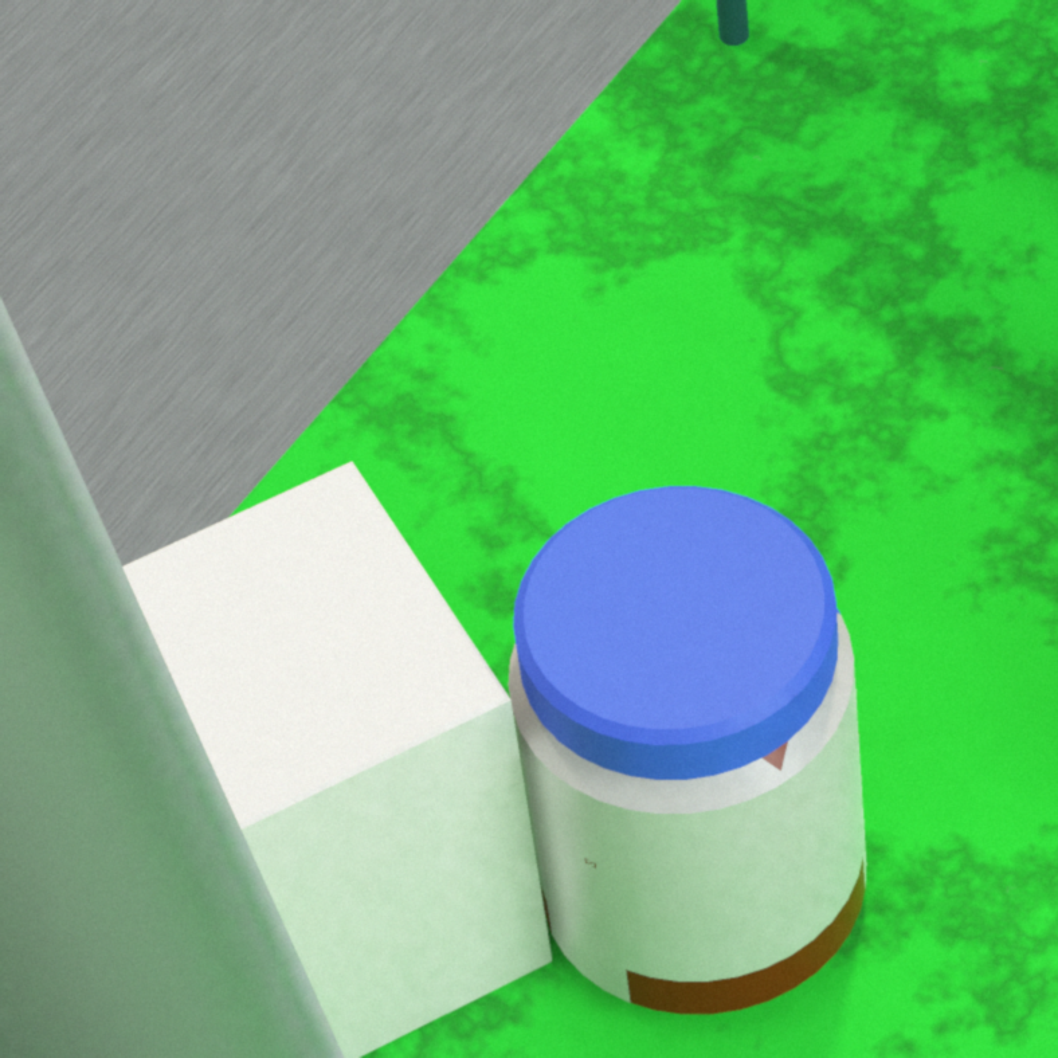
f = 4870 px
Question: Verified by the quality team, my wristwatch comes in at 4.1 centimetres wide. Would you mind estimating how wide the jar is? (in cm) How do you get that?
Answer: Depth ≈ 89.4 cm
Edges: (524, 776), (857, 723)
Apparent size = sqrt((857 - 524)^2 + (776 - 723)^2) = 337 px
Actual size = depth * apparent size / focal length = 89.4 * 337 / 4870 = 6.2 cm
